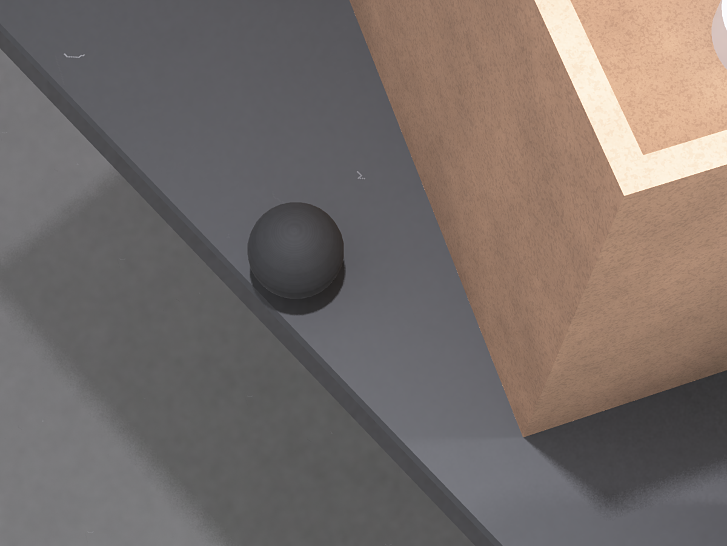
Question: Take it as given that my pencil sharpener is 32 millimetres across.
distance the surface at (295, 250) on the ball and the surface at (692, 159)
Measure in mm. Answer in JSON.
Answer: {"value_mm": 220}

